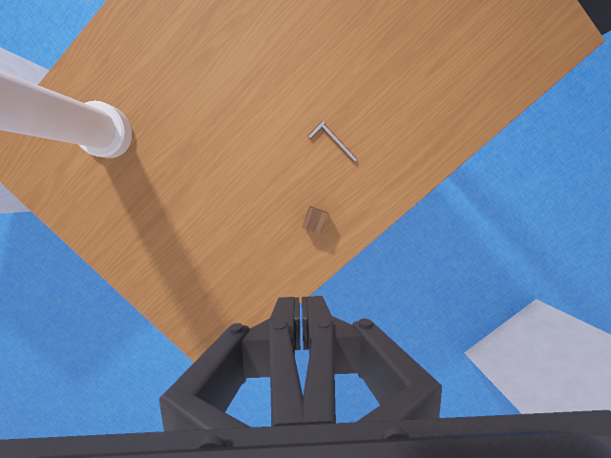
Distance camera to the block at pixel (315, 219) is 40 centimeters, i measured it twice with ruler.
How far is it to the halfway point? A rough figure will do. 20 centimeters
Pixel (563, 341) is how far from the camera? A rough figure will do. 117 centimeters
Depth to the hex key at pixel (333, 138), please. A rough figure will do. 41 centimeters
